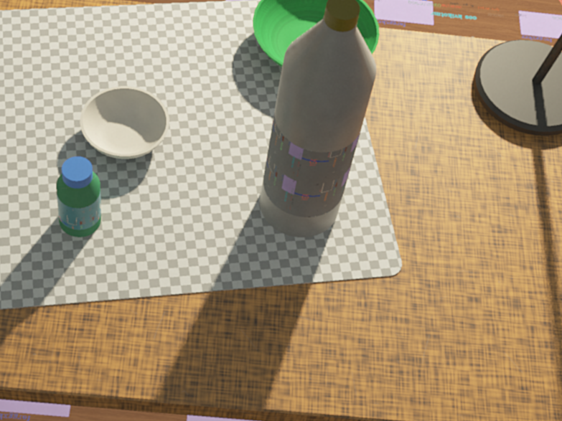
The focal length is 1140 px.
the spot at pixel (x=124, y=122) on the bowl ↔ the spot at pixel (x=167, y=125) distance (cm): 5.8
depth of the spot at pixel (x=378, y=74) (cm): 137.8
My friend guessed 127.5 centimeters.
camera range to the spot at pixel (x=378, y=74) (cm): 137.8
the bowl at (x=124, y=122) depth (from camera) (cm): 128.8
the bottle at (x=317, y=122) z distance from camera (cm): 106.8
